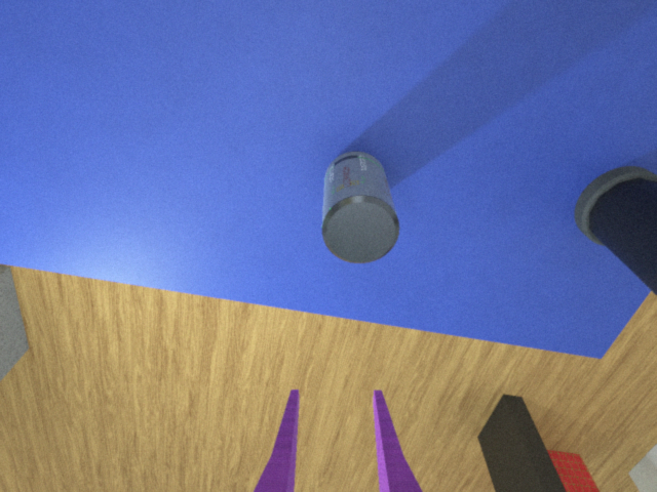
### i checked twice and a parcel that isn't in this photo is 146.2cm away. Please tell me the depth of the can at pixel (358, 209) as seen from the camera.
34.2cm

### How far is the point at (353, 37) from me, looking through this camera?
38.7cm

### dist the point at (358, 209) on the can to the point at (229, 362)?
149.5cm

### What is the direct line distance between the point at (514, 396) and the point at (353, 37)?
176.8cm

